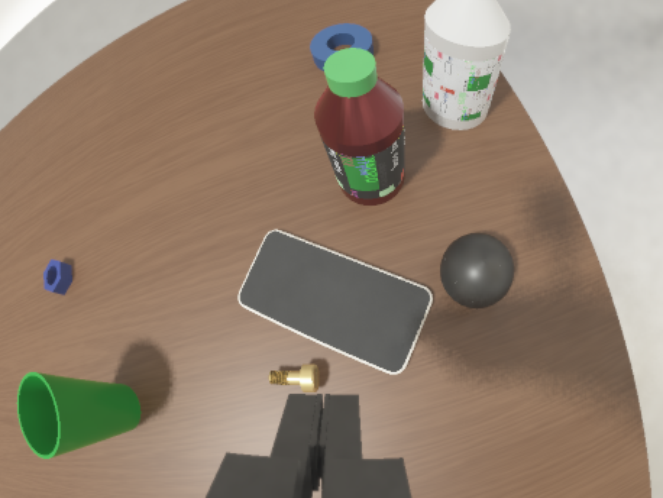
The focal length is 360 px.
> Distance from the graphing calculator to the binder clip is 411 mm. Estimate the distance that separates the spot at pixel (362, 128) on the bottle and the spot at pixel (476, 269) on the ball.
approximately 118 mm
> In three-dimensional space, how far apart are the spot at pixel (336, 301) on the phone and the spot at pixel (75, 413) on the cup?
approximately 236 mm
